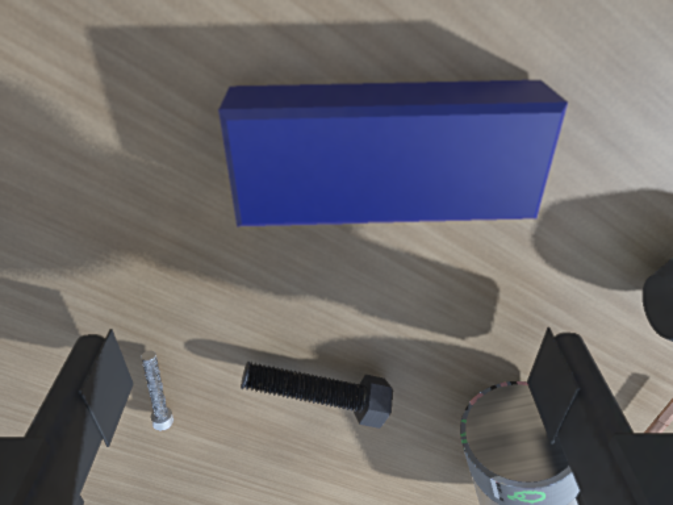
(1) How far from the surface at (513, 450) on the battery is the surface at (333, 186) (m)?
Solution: 0.092
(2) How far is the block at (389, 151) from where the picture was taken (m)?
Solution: 0.087
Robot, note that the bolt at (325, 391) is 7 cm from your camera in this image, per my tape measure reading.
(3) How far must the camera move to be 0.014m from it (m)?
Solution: 0.056
